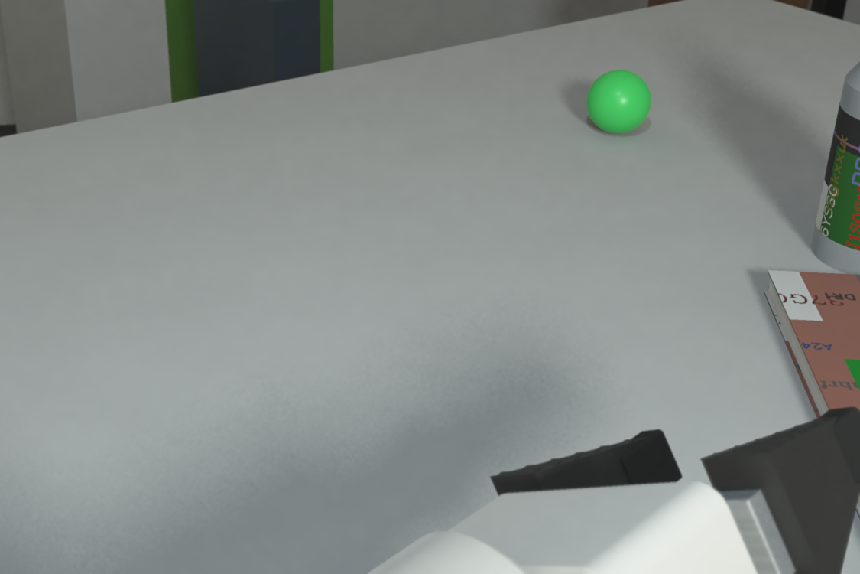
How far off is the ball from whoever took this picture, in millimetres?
approximately 802 mm
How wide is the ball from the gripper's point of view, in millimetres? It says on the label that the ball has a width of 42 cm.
That 42 cm doesn't fit this picture. I'd estimate 42 mm.
